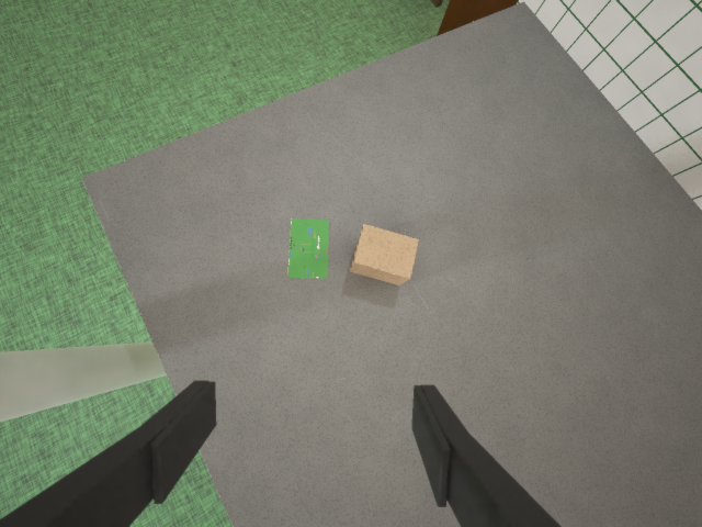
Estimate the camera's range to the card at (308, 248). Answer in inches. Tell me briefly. Looks like 15.4 inches.
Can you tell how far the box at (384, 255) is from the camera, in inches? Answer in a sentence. I'd say 13.5 inches.
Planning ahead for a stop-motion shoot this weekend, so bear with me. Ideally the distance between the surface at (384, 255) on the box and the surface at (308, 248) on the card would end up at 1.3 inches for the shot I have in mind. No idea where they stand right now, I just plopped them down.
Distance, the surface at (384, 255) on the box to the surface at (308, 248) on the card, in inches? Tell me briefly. Just about 4.4 inches.
